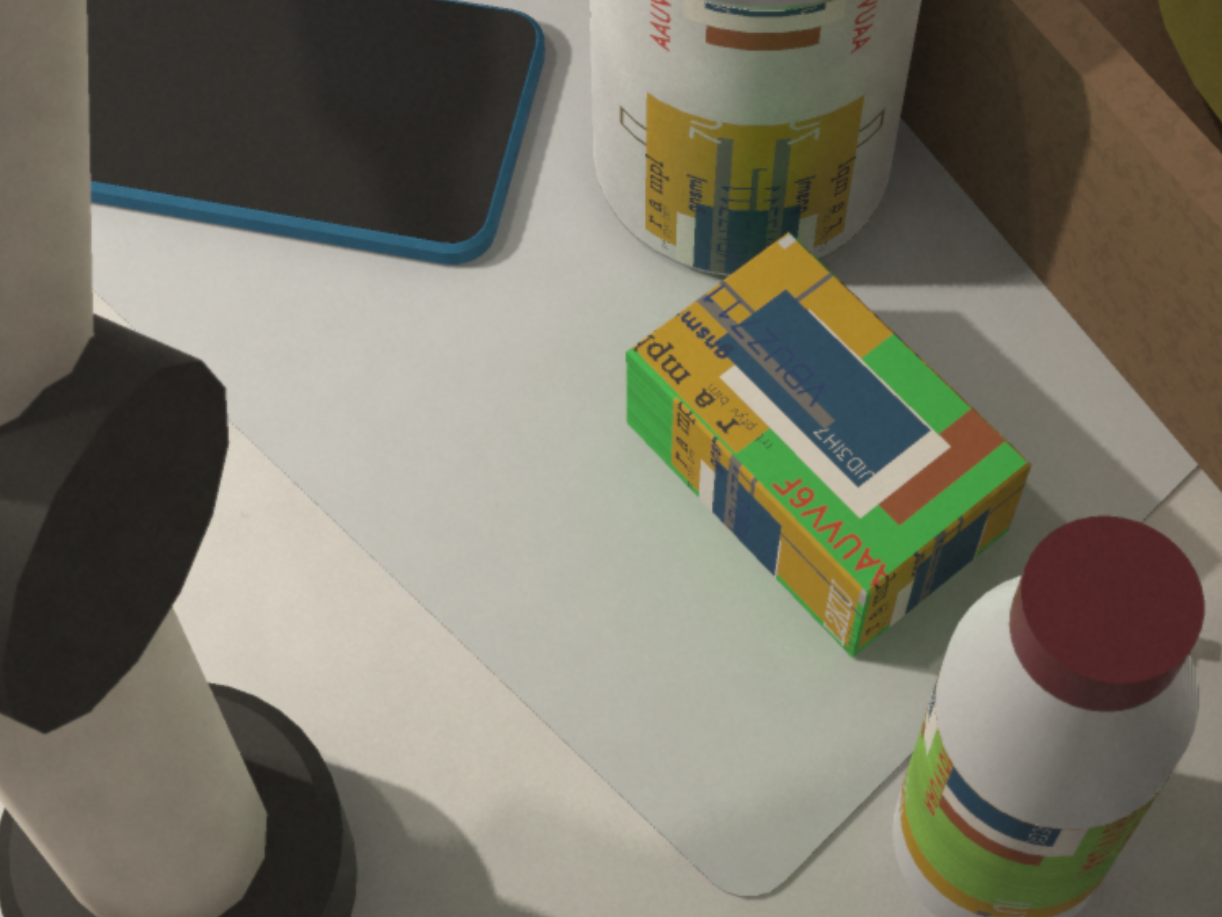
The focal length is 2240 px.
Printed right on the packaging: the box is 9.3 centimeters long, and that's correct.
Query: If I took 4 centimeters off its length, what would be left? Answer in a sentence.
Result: That would be 5.3 centimeters.
